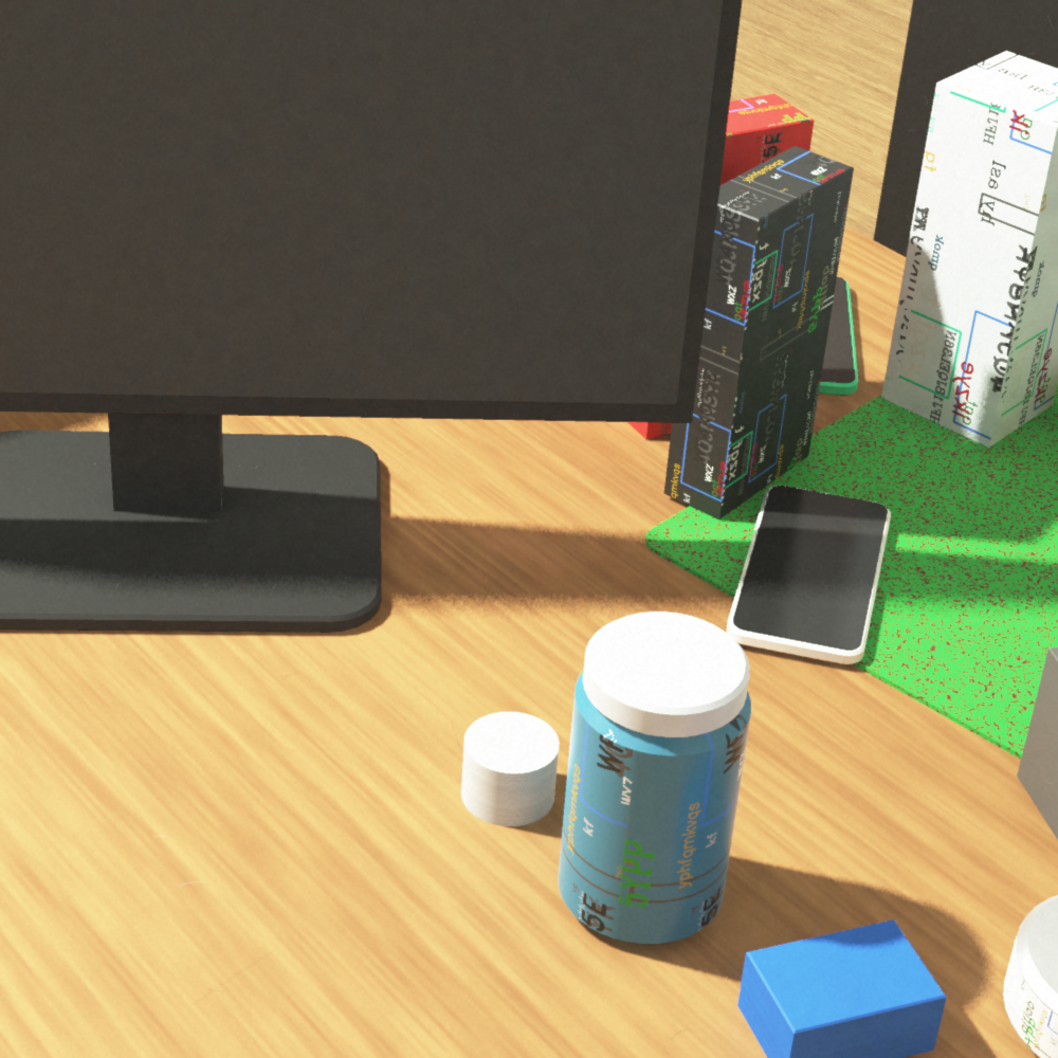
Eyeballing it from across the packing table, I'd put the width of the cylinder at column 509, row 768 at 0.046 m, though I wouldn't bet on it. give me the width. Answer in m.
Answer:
0.04
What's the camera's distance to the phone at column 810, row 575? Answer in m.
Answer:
1.096
